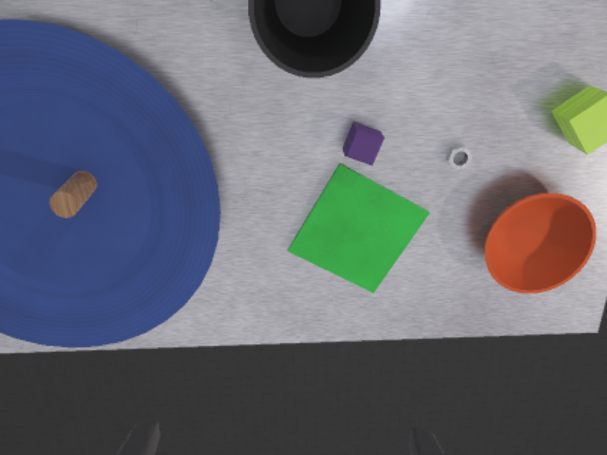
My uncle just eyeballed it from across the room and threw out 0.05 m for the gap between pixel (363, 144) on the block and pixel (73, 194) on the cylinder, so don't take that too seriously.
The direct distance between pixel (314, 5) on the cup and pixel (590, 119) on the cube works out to 0.2 m.
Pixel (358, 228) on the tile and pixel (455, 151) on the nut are 0.09 m apart.
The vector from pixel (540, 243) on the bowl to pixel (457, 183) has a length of 0.09 m.
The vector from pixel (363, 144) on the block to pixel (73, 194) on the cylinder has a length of 0.2 m.
